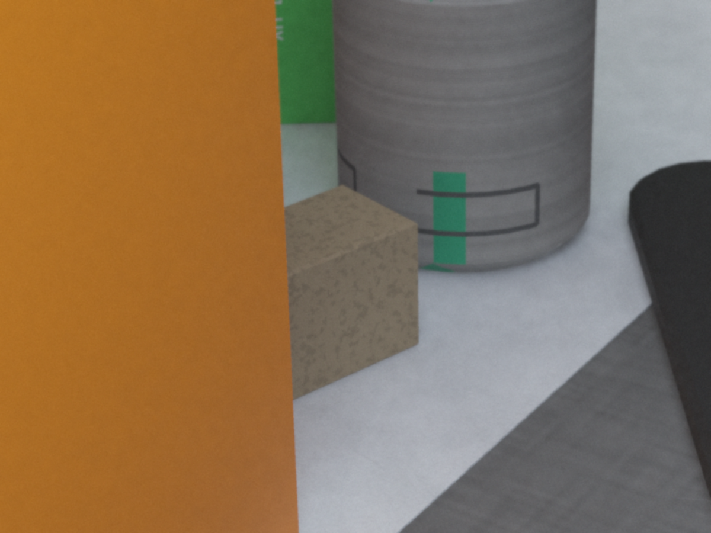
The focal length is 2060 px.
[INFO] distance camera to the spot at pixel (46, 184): 33.6cm
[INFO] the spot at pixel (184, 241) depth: 38.7cm
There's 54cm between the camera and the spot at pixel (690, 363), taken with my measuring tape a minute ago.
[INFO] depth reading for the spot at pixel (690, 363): 54cm
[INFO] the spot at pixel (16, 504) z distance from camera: 36.2cm
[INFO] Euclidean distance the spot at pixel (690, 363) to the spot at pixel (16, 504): 23.2cm
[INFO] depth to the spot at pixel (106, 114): 36.8cm
